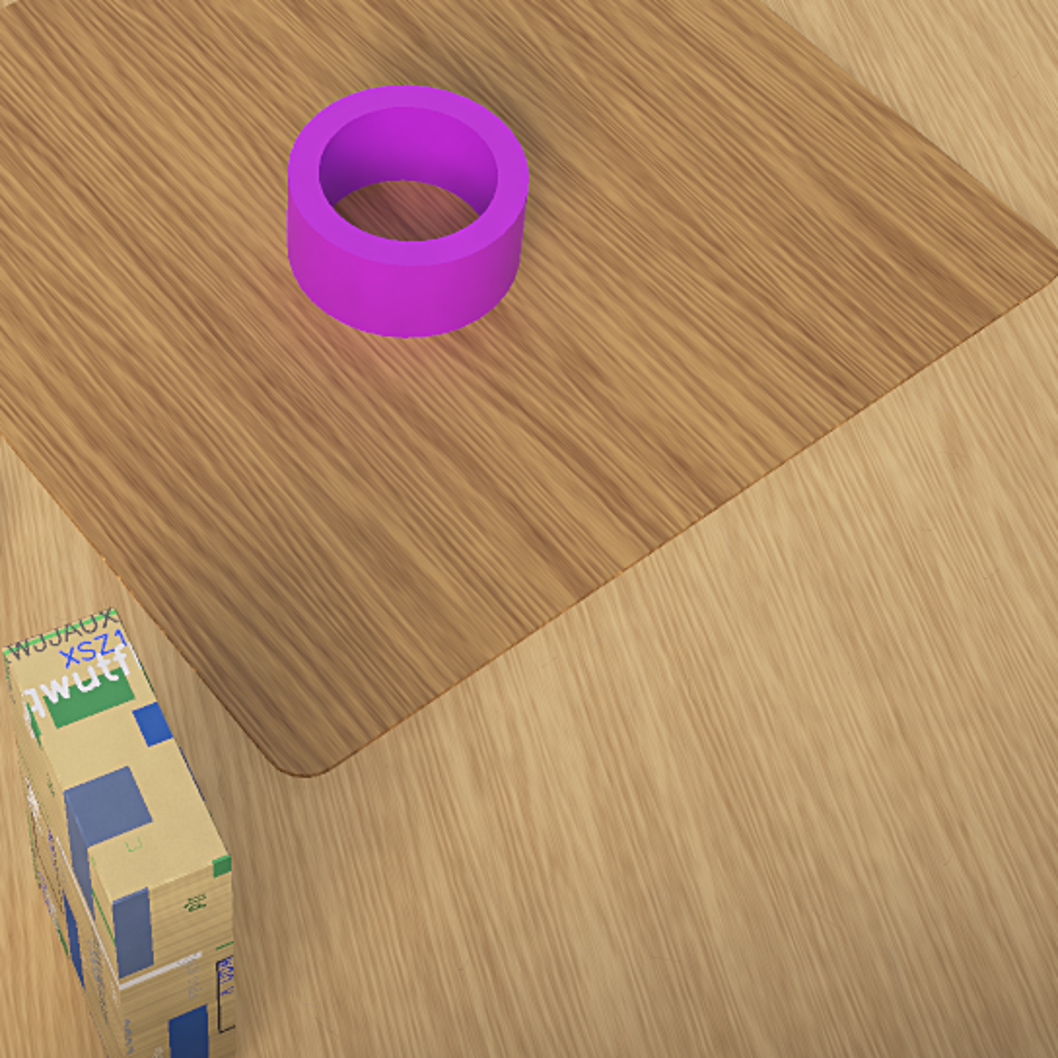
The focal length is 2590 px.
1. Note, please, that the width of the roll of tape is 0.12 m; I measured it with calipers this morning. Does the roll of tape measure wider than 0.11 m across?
Yes.
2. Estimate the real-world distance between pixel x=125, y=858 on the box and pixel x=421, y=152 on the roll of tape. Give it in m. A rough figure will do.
0.54 m.
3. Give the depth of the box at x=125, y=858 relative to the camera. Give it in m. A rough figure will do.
0.94 m.
